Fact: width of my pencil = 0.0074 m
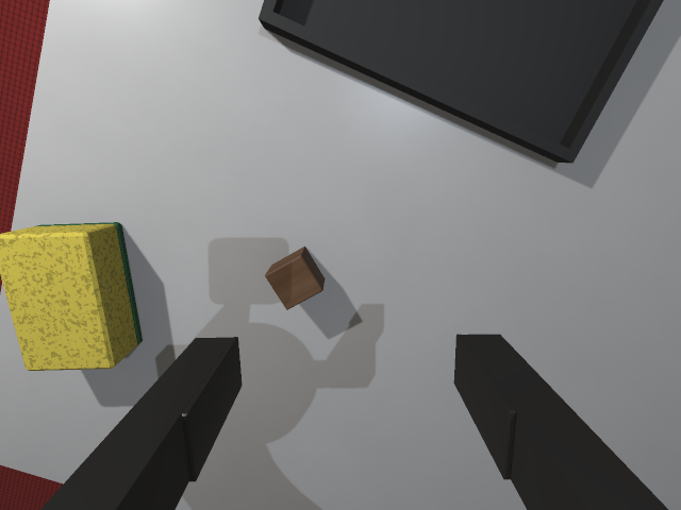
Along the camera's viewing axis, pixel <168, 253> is 0.27 m out.
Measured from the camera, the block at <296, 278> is 0.24 m away.
